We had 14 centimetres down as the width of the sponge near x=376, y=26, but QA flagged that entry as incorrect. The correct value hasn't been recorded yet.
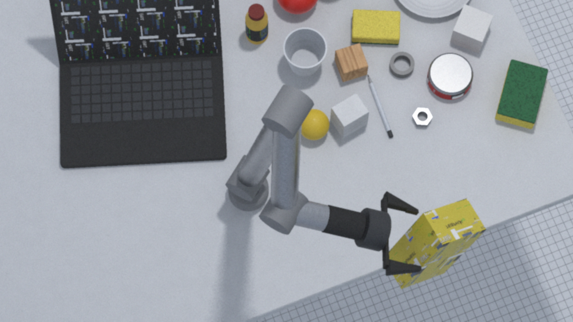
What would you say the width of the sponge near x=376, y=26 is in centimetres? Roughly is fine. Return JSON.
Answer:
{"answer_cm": 9}
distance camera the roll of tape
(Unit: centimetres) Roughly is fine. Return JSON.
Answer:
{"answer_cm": 312}
